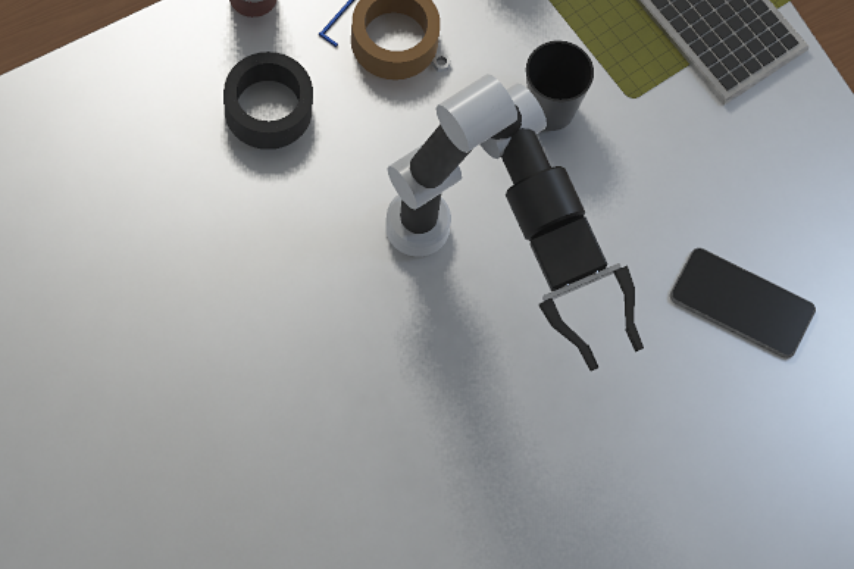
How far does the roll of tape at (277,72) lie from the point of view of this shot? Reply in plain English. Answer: In camera coordinates, the roll of tape at (277,72) has a depth of 344 centimeters.
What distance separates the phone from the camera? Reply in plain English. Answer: Seen from the camera, the phone lies at a depth of 333 centimeters.
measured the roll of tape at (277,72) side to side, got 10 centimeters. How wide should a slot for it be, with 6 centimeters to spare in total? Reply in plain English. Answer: That comes to 16 centimeters.
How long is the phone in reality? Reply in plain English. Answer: Along its longest axis, the phone measures 15 centimeters.
